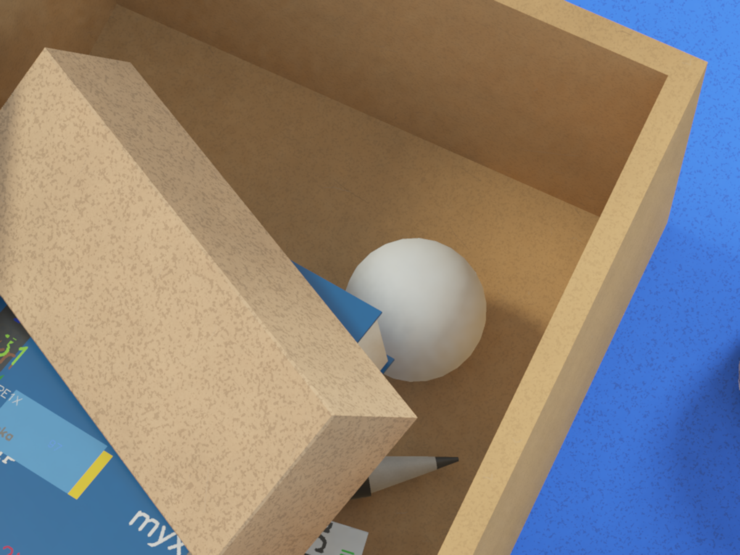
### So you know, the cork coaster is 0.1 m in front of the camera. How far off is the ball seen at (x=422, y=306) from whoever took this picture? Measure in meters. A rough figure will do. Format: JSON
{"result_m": 1.13}

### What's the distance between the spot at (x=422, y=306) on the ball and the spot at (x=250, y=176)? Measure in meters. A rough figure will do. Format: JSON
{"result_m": 0.12}

